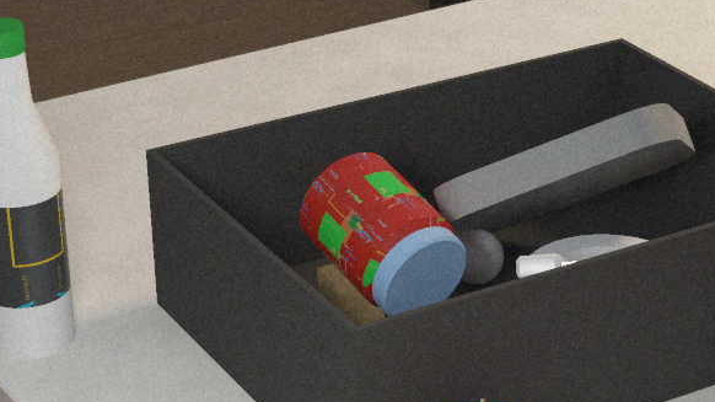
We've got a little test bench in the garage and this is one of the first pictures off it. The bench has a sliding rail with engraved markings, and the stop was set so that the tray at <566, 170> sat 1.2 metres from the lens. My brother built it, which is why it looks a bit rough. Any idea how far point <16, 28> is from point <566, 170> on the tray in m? Roughly 0.3 metres.
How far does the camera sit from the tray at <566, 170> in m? 1.2 metres.
